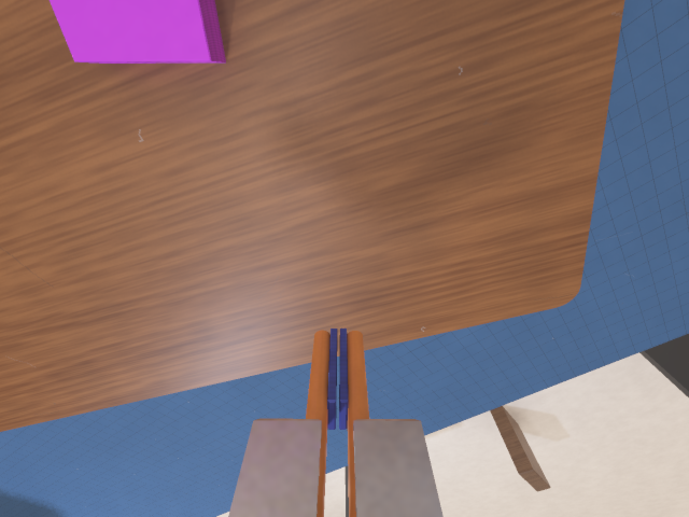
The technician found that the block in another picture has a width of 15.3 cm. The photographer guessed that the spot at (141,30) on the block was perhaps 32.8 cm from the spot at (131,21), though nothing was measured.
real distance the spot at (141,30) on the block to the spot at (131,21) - 0.3 cm
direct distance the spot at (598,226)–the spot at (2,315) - 35.8 cm
